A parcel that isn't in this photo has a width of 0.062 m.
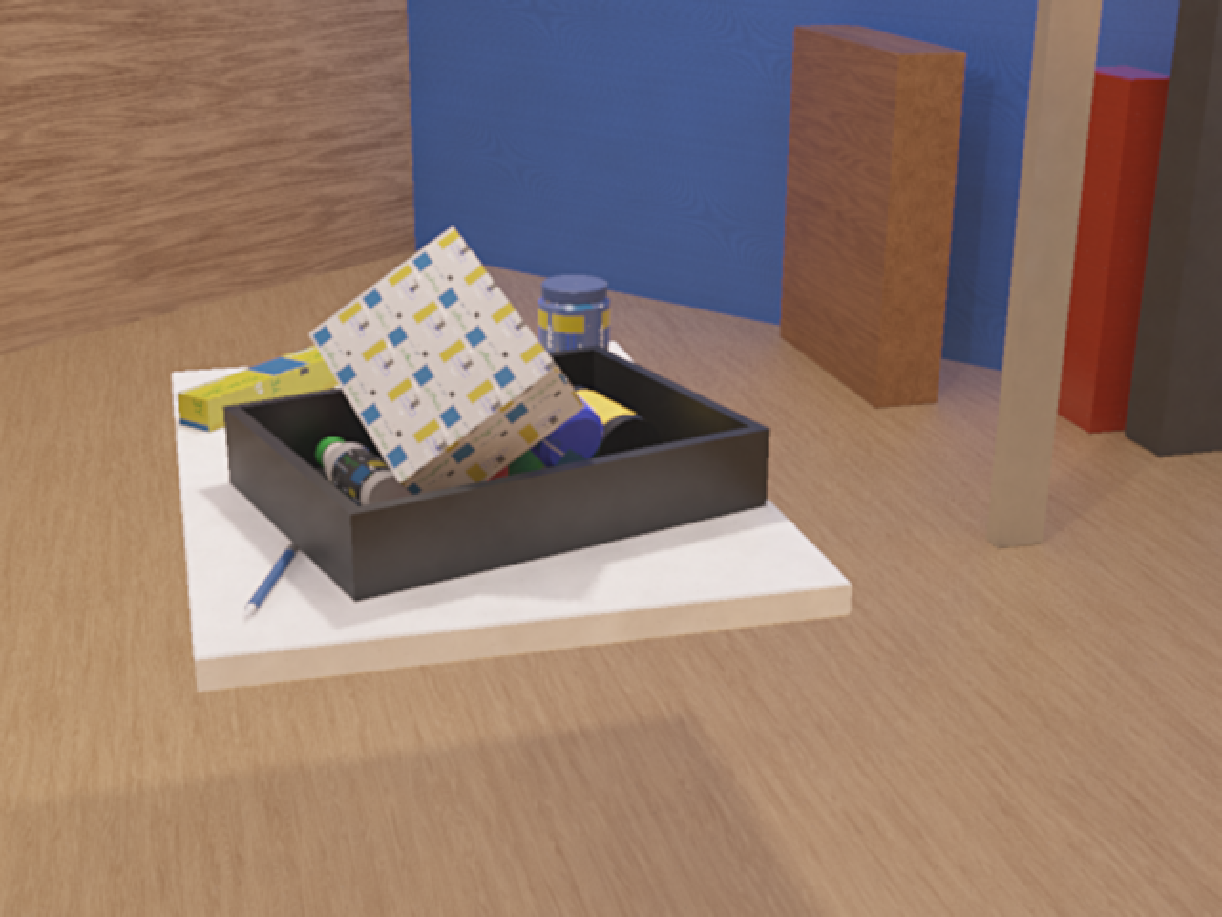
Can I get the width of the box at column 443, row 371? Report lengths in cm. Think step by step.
Depth ≈ 135.1 cm
Opposite edges: (367, 429), (517, 317)
Apparent span = √((517 - 367)² + (429 - 317)²) = 187 px
Focal length ≈ 1630 px
Real span = depth · apparent span / focal length = 135.1 · 187 / 1630 = 15.5 cm
